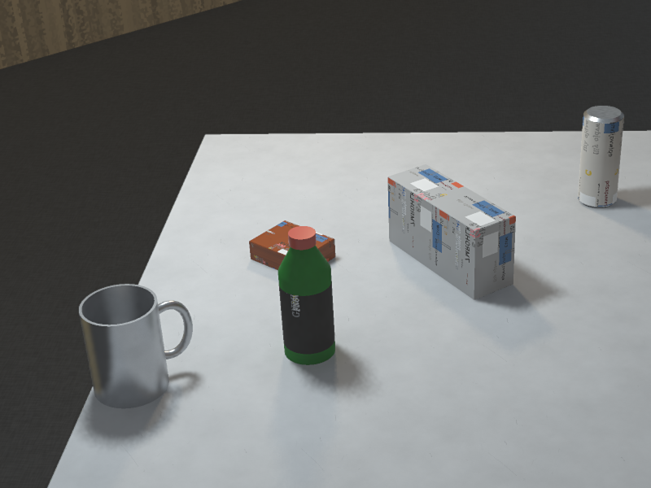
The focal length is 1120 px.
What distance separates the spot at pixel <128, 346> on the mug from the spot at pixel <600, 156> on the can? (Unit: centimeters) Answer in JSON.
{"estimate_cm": 70.2}
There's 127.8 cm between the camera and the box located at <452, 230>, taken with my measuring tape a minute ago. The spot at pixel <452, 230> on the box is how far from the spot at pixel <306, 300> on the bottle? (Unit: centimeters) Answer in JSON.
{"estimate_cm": 22.1}
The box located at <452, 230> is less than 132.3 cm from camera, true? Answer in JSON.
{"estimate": true}
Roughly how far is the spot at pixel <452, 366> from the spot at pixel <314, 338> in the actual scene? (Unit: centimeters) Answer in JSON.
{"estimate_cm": 14.7}
